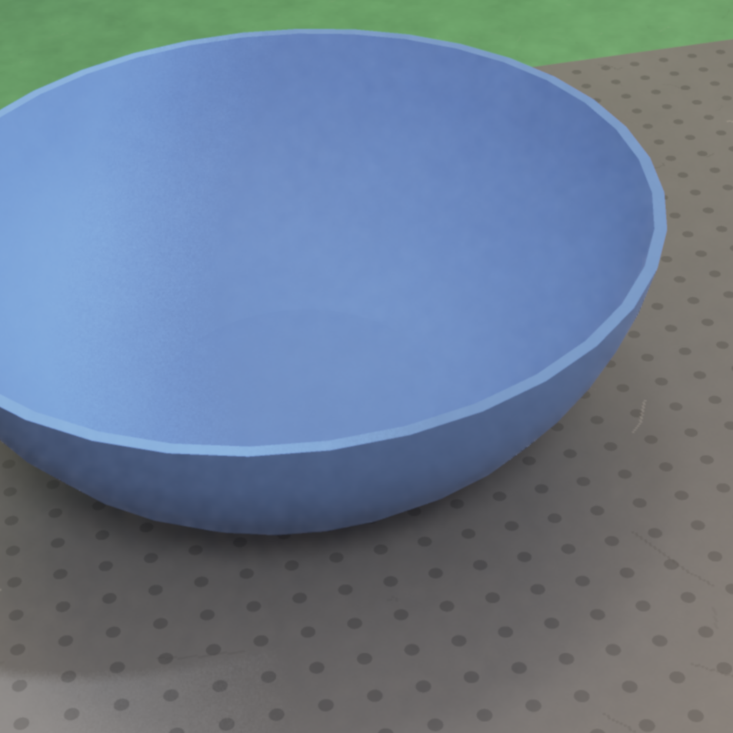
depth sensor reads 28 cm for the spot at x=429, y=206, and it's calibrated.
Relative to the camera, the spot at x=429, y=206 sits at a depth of 28 cm.
